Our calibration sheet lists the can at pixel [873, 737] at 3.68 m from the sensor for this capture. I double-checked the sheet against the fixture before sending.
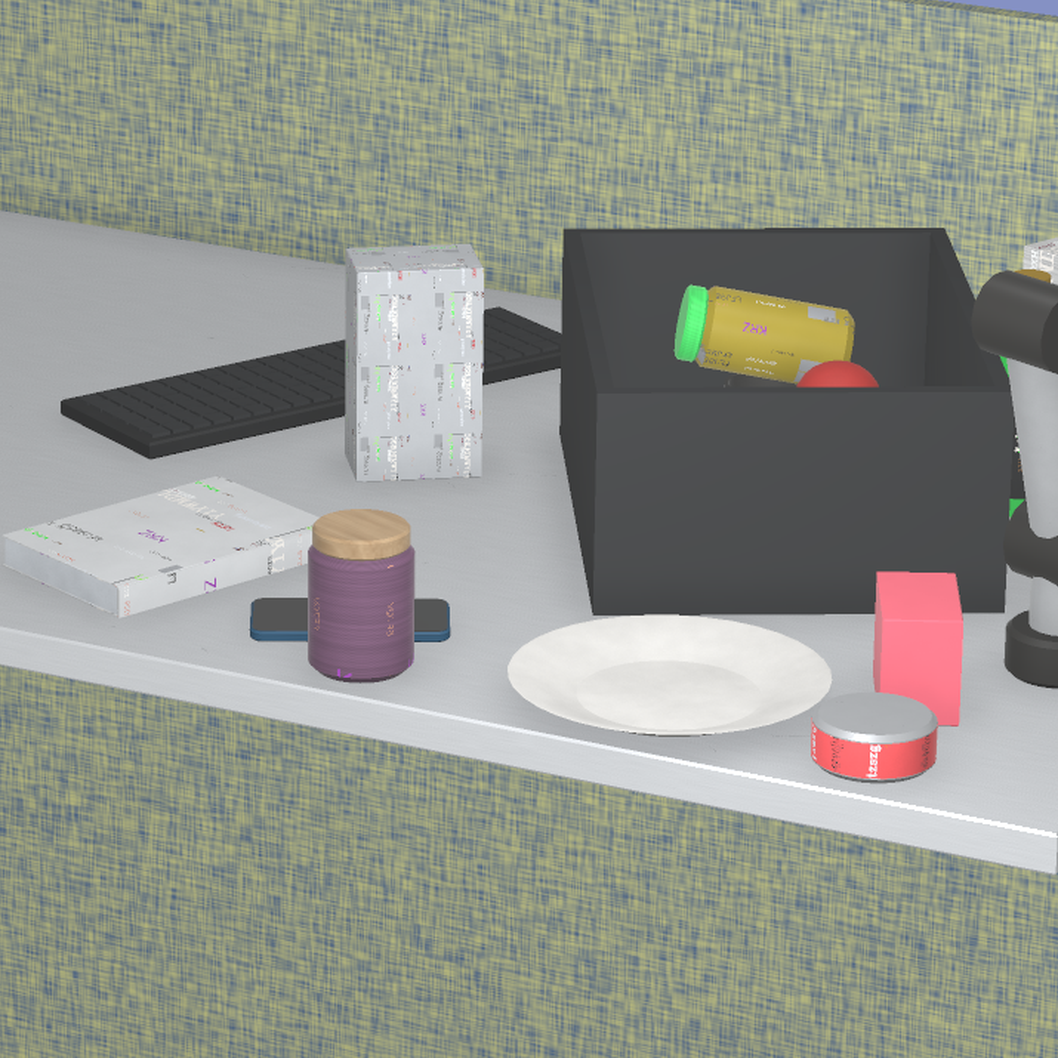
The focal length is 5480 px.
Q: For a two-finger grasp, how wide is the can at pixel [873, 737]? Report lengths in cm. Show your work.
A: Depth = 368.0 cm (given)
Opposite edges: (811, 737), (935, 737)
Apparent size = 935 − 811 = 124 px
Actual size = depth × apparent size / focal length = 368.0 × 124 / 5480 = 8.3 cm
